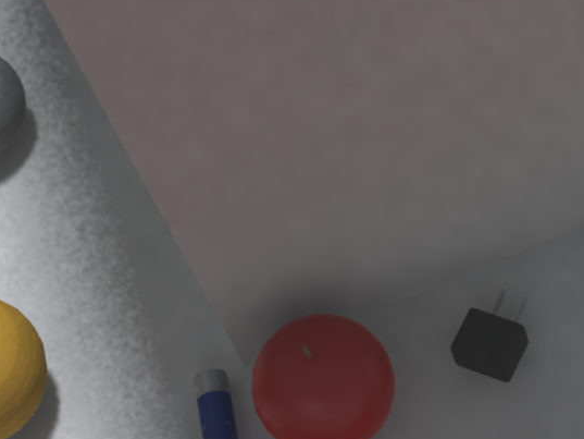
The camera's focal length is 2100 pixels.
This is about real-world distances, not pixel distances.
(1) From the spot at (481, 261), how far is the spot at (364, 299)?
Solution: 66mm
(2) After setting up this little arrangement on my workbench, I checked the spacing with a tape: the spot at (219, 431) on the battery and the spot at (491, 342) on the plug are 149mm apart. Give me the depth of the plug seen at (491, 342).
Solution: 1081mm
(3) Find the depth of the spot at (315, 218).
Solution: 1040mm
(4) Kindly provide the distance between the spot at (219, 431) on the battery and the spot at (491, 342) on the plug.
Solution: 149mm
